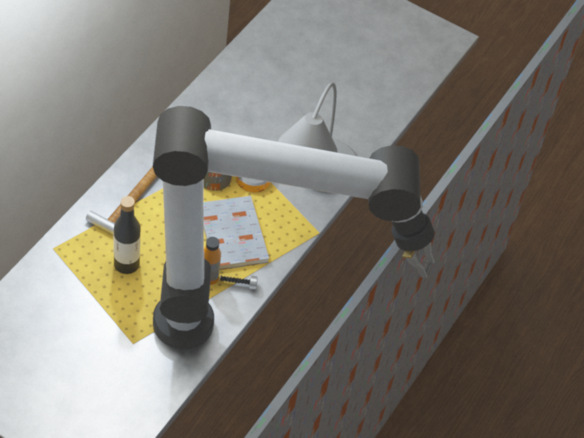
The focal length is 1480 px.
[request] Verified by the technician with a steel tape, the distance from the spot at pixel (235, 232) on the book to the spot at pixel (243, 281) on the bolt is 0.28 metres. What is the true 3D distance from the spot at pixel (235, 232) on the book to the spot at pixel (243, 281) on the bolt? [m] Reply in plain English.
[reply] That's given as 0.28 metres.
